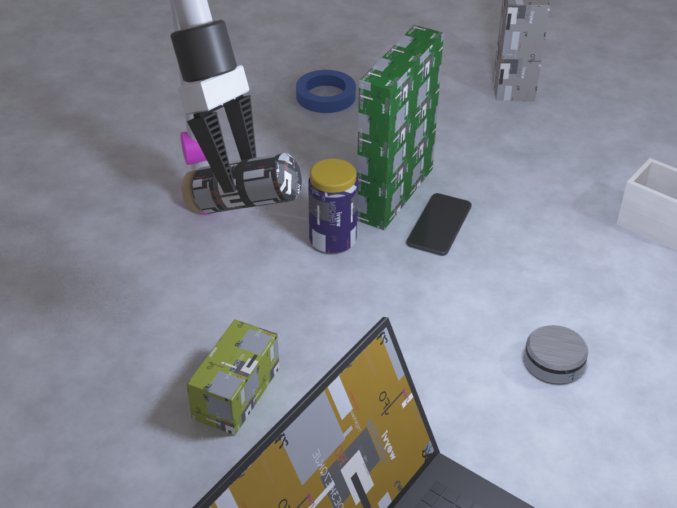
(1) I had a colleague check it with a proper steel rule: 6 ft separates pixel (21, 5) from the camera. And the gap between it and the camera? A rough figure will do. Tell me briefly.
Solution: The camera sees pixel (21, 5) at a depth of 6 ft.
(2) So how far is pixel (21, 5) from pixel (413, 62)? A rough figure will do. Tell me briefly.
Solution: A straight line from pixel (21, 5) to pixel (413, 62) would be 3 ft long.
